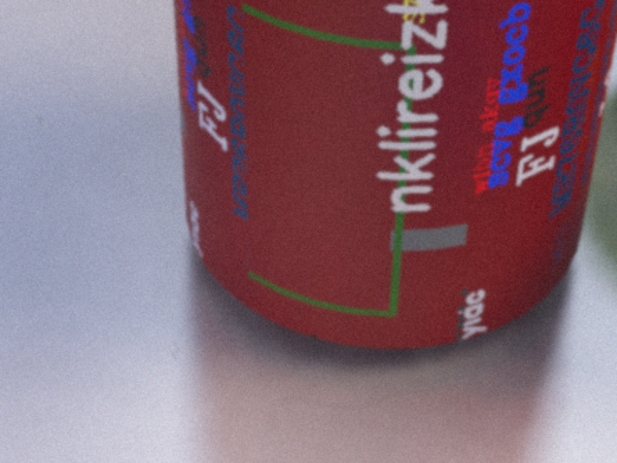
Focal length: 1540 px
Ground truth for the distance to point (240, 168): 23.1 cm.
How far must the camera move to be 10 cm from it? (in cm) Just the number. 13.1
